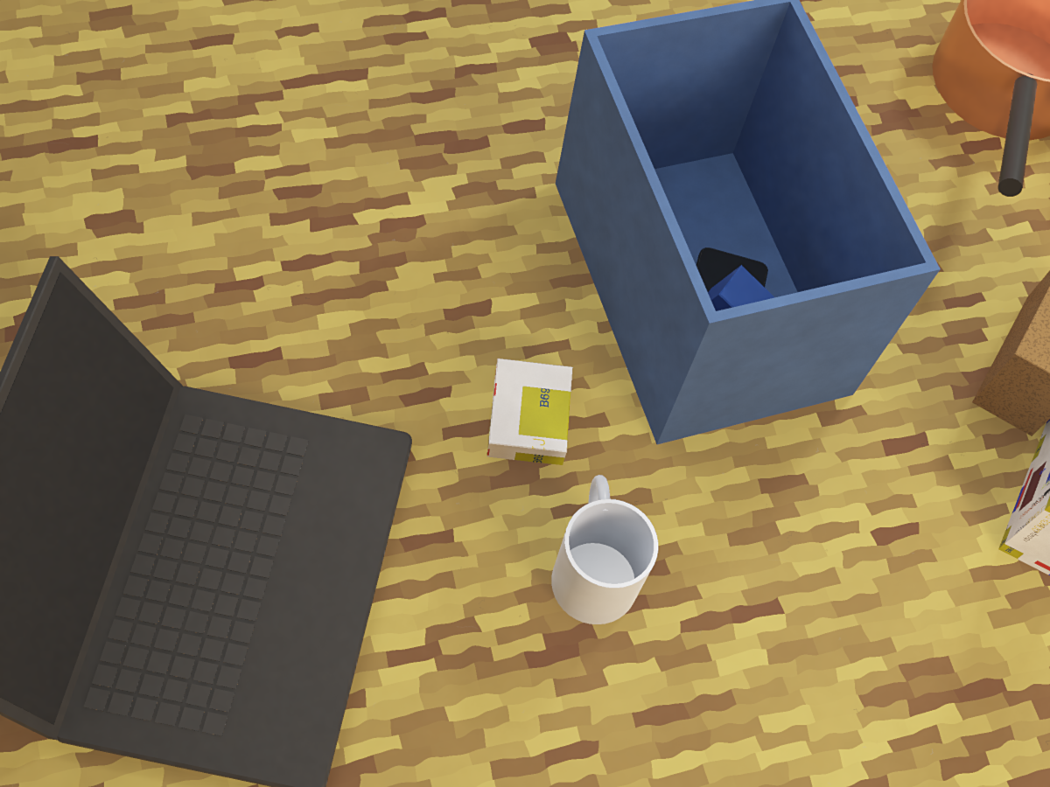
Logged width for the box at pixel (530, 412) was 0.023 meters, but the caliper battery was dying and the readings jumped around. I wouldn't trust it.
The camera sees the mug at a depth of 1.131 meters.
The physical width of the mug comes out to 0.078 meters.
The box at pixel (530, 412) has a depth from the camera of 1.16 meters.
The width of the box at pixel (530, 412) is 0.069 meters.
